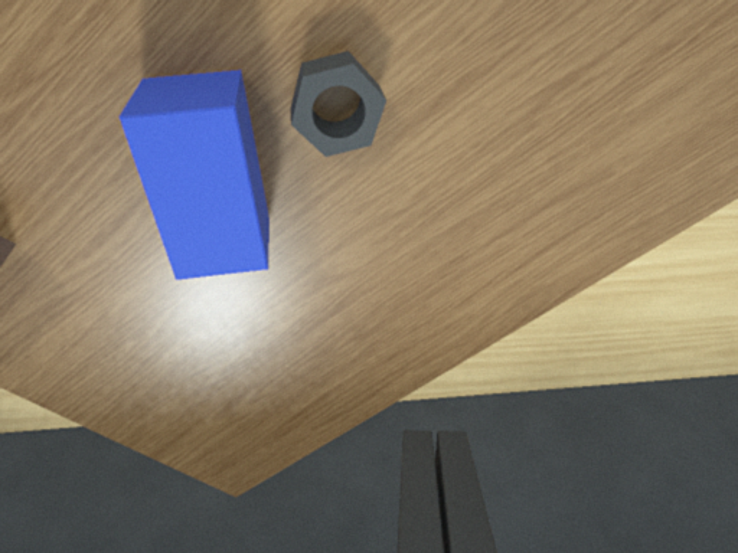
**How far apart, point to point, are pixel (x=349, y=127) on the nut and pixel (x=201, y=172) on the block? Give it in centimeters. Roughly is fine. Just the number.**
7

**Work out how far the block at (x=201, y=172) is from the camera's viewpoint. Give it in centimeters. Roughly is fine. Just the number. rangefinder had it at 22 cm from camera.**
22

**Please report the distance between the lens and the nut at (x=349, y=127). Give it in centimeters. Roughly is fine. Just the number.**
25

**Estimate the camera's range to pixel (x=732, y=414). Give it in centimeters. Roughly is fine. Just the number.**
76

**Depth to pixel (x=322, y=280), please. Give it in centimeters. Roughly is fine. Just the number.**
32

